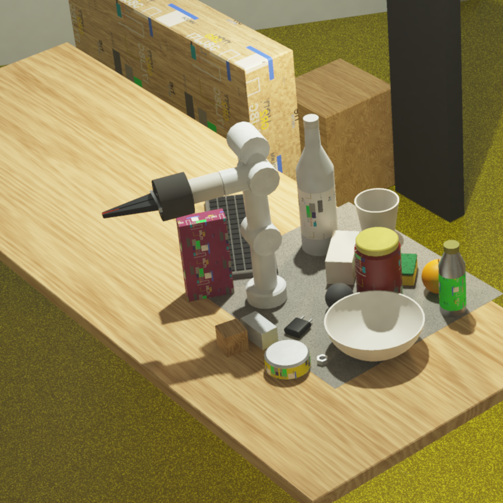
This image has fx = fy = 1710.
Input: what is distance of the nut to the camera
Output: Roughly 3.17 meters from the viewpoint.
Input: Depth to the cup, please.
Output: The depth is 3.53 meters.
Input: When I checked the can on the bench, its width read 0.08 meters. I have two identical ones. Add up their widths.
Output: That would be 0.16 meters.
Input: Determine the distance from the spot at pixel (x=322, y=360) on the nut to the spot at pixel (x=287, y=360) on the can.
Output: 0.07 meters
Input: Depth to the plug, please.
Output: 3.08 meters from the camera.
